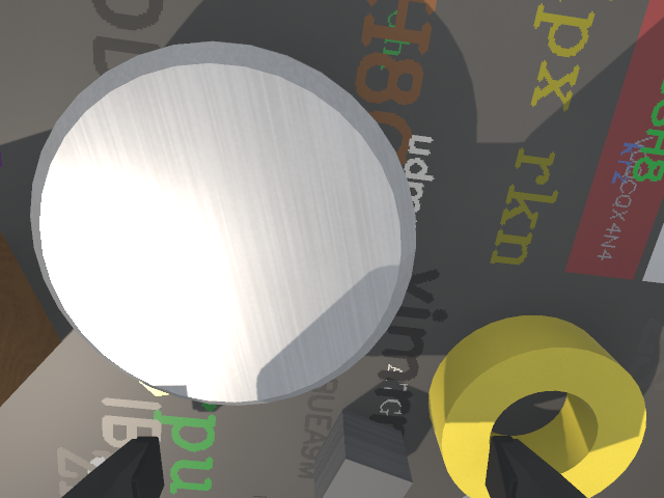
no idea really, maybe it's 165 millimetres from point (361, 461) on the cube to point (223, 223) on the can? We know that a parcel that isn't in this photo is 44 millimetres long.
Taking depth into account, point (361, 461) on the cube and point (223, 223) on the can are 85 millimetres apart.
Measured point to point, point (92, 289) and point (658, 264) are 156 millimetres apart.
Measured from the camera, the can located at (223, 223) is 105 millimetres away.
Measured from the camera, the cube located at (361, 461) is 145 millimetres away.
